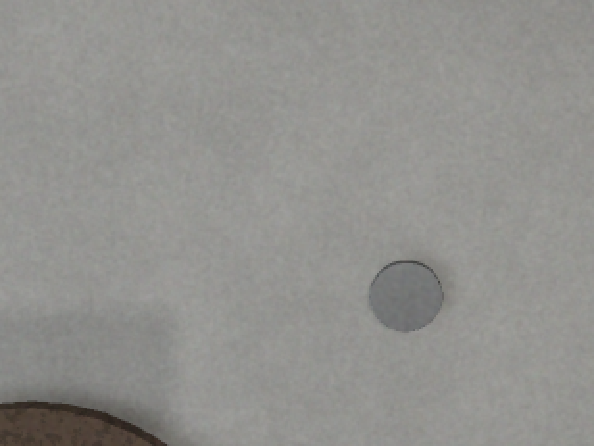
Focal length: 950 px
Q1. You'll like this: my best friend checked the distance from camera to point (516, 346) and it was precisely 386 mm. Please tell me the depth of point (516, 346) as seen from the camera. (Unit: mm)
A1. 386 mm.

